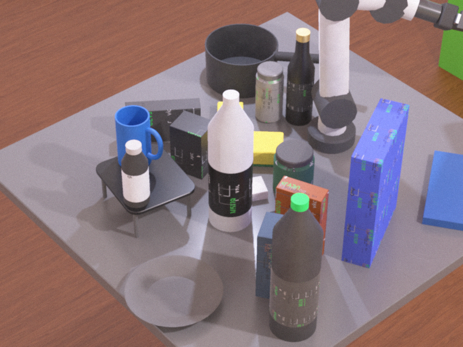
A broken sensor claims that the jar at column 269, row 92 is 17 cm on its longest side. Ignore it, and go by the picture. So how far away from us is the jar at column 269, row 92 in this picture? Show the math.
True size ≈ 13.9 cm
Endpoints: (268, 122), (270, 61)
Size in the image = sqrt((270 - 268)^2 + (122 - 61)^2) = 61 px
Focal length ≈ 1150 px
Depth = focal length * true size / size in the image = 1150 * 13.9 / 61 = 262.0 cm
